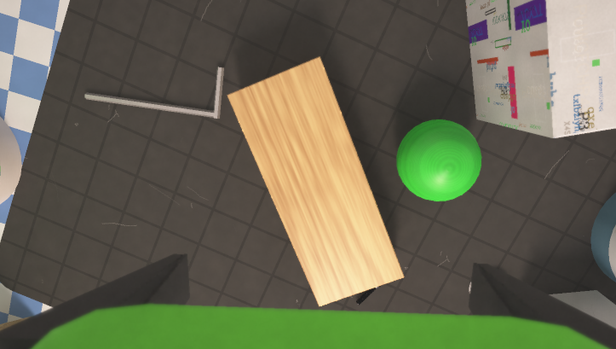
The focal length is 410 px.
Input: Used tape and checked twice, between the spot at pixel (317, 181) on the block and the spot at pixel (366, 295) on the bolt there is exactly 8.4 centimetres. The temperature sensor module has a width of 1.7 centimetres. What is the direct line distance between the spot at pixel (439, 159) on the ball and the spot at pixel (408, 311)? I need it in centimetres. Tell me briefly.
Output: 10.6 cm
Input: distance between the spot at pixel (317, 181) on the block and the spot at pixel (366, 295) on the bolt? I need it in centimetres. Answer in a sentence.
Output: It's 8.4 cm, as stated.
